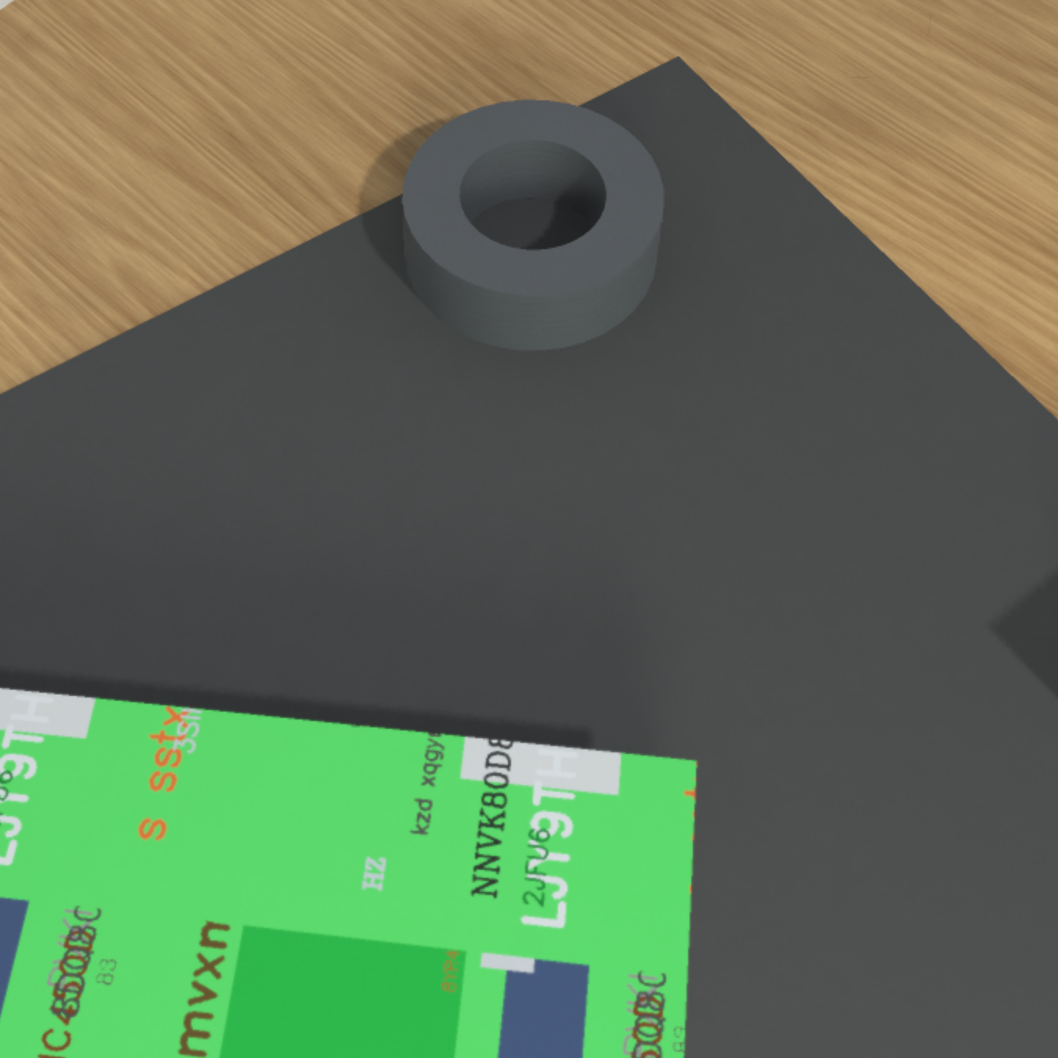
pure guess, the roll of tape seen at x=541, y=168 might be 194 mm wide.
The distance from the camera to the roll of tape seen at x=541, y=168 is 416 mm.
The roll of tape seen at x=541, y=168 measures 55 mm across.
